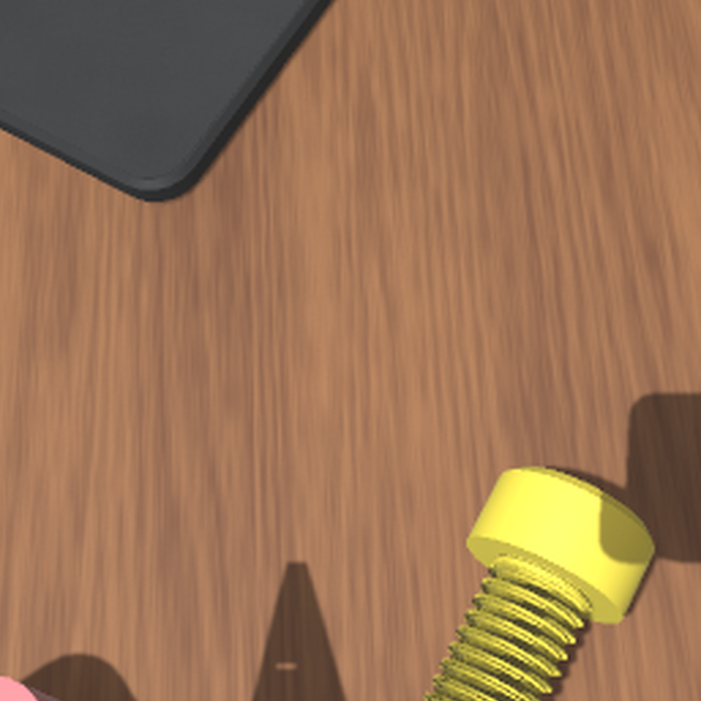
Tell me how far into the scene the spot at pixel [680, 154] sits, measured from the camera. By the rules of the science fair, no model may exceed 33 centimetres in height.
Somewhere near 26.8 centimetres.
